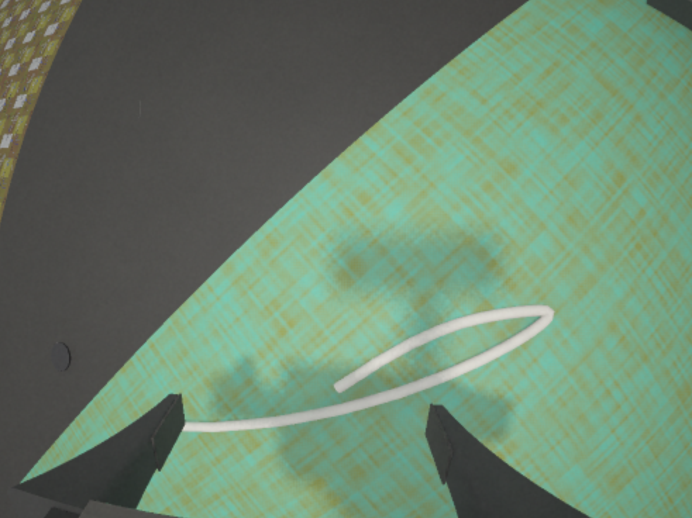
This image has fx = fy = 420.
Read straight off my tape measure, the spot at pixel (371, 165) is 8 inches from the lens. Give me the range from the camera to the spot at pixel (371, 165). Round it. No need to estimate: it's 8 inches.
